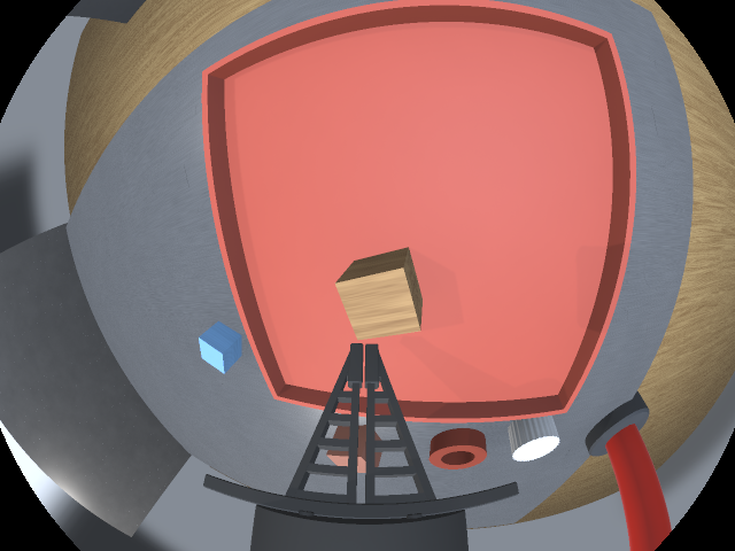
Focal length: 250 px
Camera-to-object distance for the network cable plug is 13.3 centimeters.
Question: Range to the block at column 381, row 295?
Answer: 10.9 centimeters

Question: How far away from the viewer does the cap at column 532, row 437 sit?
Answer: 13.7 centimeters

